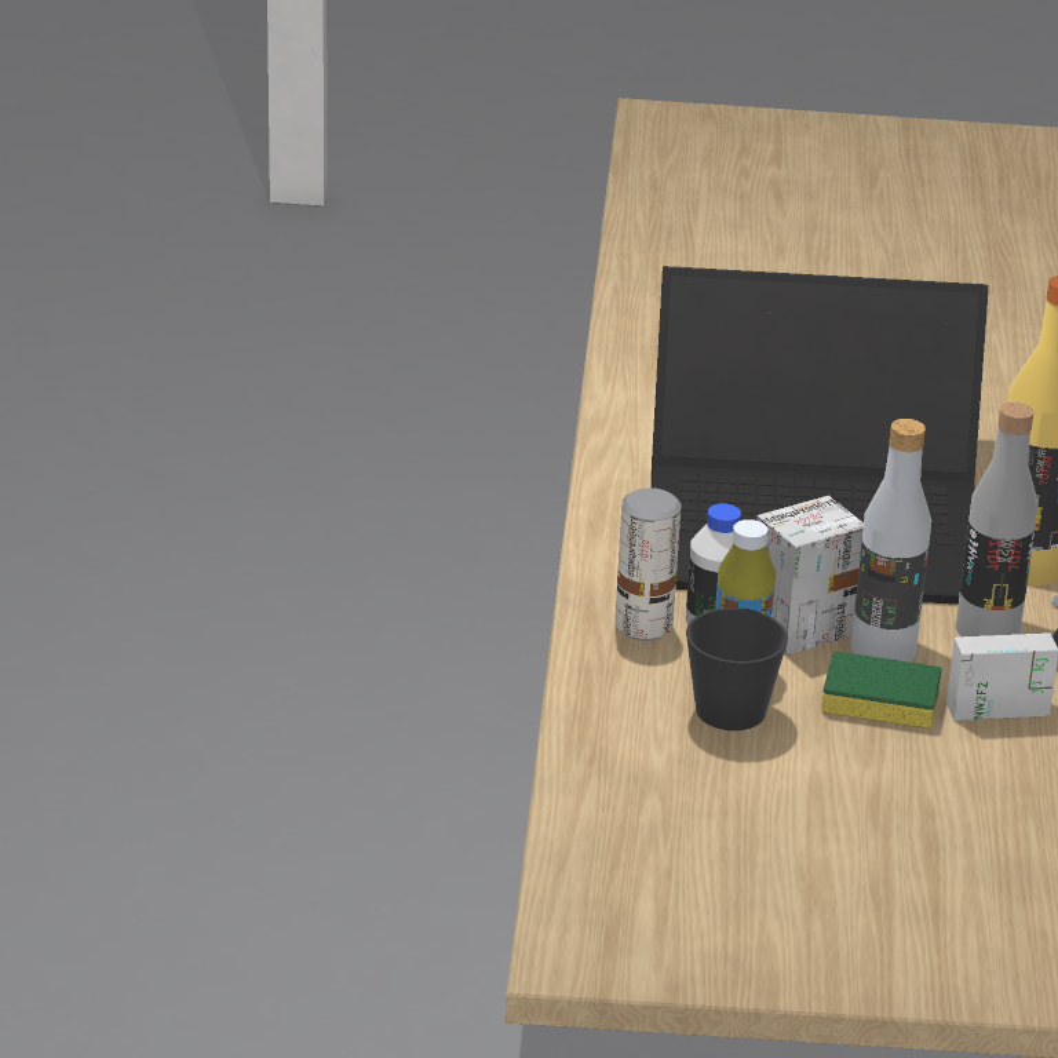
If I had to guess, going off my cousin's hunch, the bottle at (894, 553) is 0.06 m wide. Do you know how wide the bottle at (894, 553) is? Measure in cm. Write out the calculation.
Depth ≈ 263.8 cm
Edges: (863, 535), (929, 542)
Size in the image = sqrt((929 - 863)^2 + (542 - 535)^2) = 66 px
Focal length ≈ 2980 px
True size = depth * size in the image / focal length = 263.8 * 66 / 2980 = 5.8 cm
